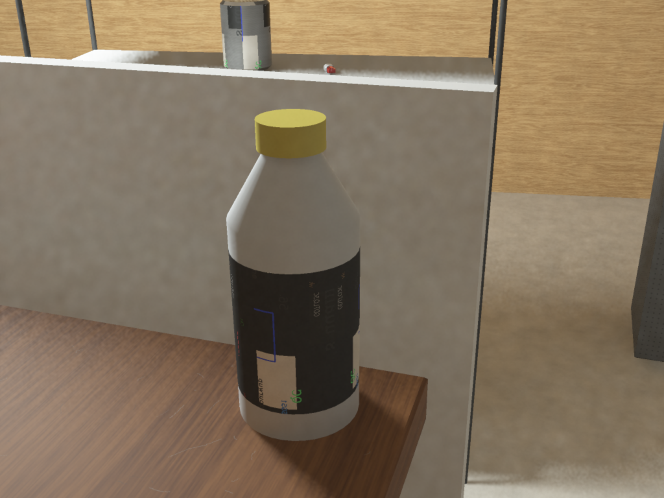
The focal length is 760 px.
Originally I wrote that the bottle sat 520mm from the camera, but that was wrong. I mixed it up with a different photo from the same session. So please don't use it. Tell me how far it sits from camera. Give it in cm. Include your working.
Actual size ≈ 5.7 cm
Endpoints: (230, 274), (359, 274)
Apparent size = 359 − 230 = 129 px
Depth = focal length × actual size ÷ apparent size = 760 × 5.7 ÷ 129 = 33.6 cm
